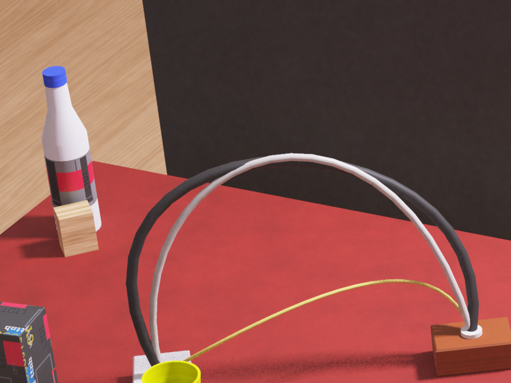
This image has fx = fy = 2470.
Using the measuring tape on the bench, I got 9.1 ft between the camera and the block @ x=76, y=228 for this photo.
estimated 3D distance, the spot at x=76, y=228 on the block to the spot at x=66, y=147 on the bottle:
0.3 ft.
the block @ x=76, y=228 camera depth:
9.1 ft.
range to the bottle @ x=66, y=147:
9.1 ft.
